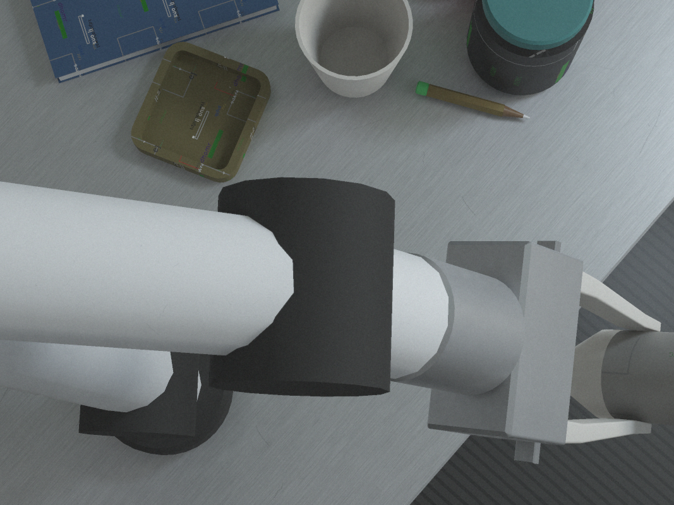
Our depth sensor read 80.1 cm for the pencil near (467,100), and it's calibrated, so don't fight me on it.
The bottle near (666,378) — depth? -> approx. 59.3 cm
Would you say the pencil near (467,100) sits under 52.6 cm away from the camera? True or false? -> false
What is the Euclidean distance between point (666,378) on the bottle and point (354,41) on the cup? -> approx. 31.6 cm
